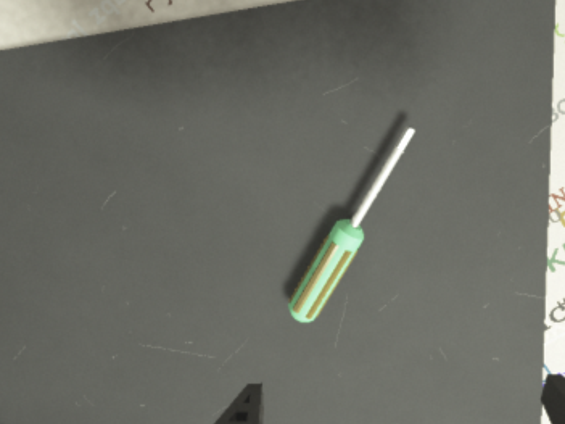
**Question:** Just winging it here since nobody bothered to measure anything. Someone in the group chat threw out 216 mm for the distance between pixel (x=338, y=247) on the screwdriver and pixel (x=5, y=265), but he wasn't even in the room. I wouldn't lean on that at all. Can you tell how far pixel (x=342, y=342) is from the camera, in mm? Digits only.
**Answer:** 290

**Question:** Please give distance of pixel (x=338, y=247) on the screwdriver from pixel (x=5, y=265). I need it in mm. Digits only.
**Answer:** 164

